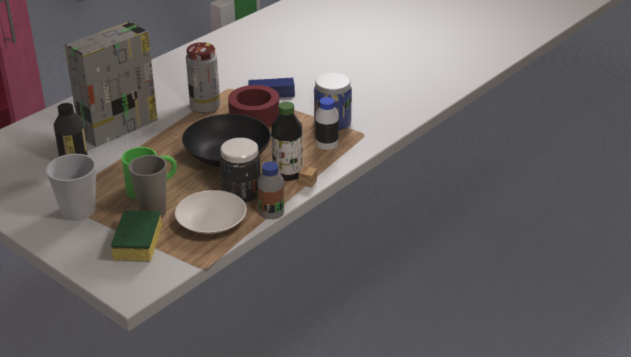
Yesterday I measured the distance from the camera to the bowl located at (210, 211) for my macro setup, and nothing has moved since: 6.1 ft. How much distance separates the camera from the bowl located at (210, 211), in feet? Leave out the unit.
6.1
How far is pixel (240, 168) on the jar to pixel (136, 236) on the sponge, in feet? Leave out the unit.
0.8
